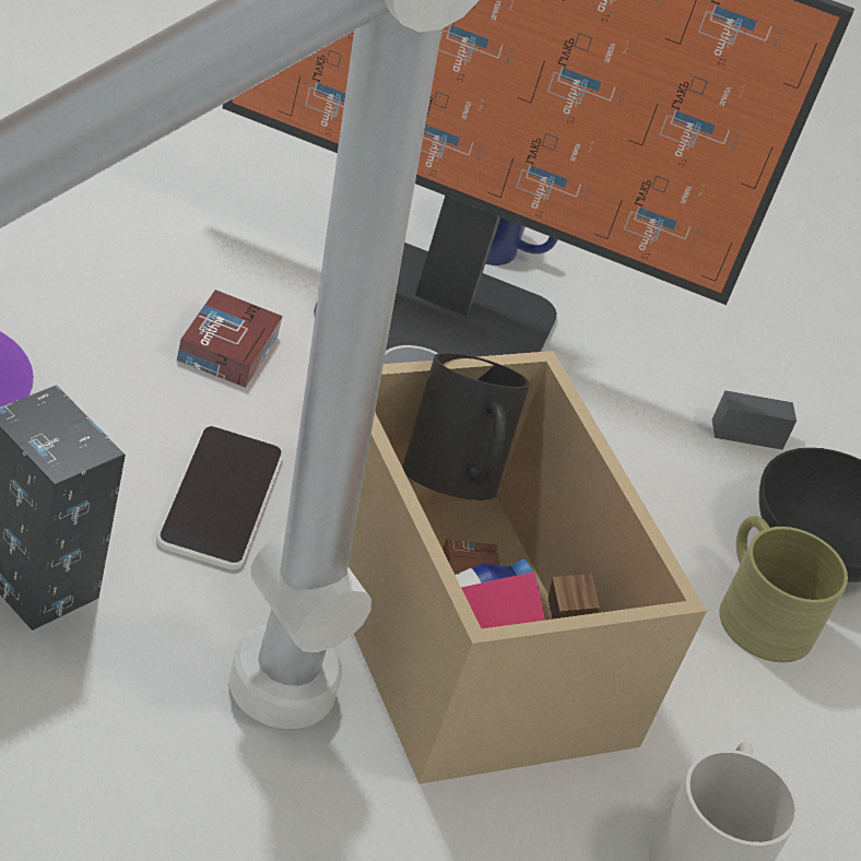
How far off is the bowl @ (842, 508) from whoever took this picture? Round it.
about 1.9 m
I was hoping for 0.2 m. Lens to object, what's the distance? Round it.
about 1.9 m
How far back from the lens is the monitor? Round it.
about 1.8 m
